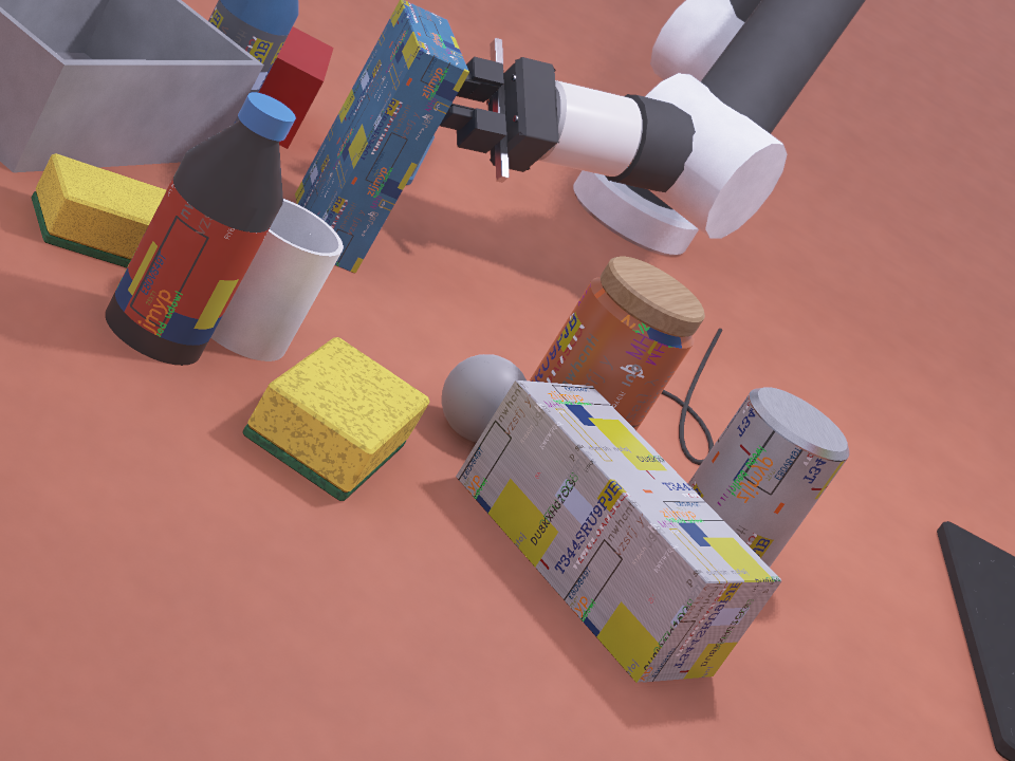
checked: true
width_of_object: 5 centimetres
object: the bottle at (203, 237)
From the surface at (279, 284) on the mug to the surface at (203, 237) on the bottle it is 7 centimetres.
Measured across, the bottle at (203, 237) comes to 5 centimetres.
